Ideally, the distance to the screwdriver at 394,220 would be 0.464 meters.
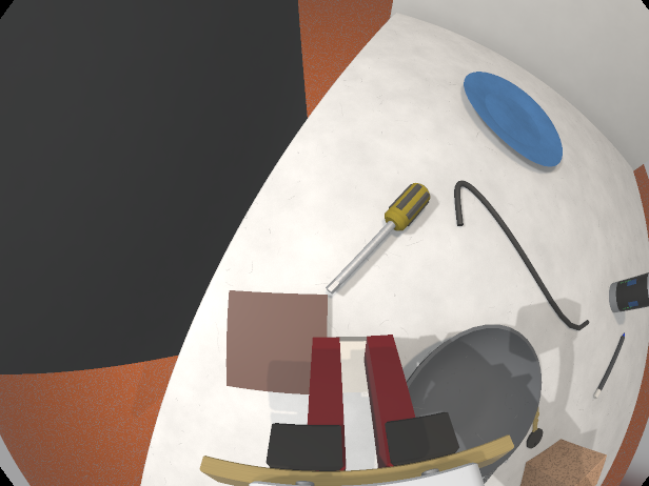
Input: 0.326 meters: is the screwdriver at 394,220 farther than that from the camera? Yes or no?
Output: no
